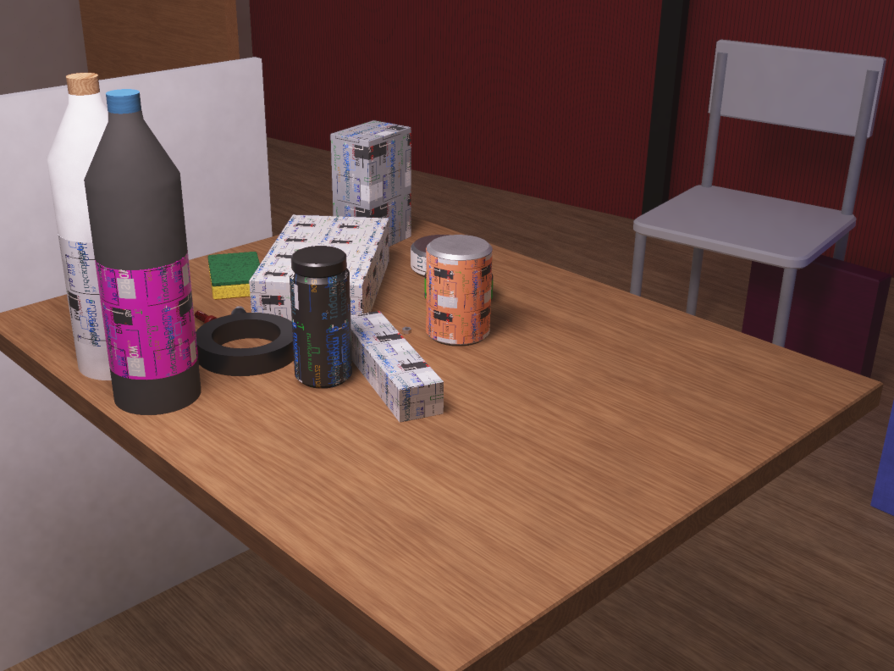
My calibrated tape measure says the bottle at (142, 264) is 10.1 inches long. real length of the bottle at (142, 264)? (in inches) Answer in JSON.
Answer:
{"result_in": 10.1}
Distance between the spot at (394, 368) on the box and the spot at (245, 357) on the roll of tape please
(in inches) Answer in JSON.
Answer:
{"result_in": 5.4}
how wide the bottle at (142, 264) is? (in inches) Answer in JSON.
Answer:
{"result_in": 2.7}
